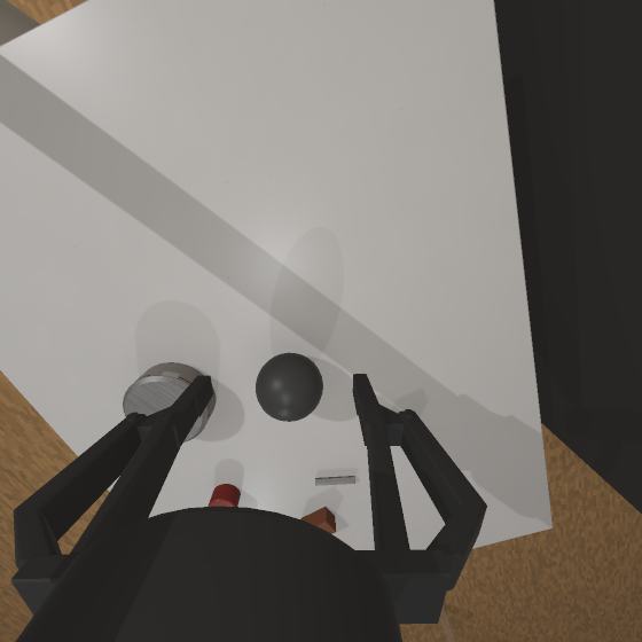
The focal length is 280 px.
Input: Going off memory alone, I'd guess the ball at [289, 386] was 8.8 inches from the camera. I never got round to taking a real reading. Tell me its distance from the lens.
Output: 9.8 inches.
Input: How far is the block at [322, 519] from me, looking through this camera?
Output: 14.8 inches.
